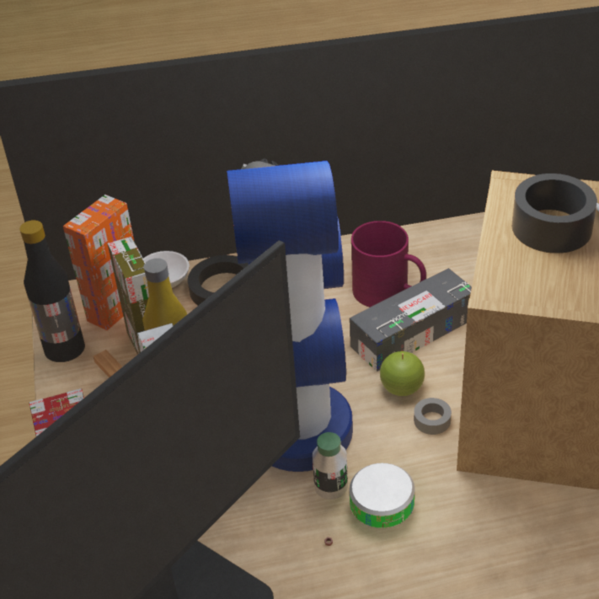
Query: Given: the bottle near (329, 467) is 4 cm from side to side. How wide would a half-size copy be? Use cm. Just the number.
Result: 2
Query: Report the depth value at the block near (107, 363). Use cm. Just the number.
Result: 147
